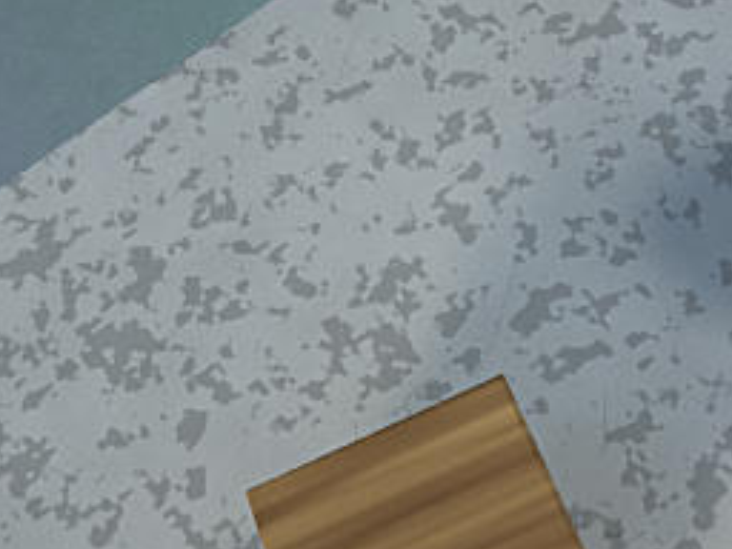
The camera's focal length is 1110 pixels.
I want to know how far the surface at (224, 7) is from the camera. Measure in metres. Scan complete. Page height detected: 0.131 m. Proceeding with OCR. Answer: I'd say 1.437 m.
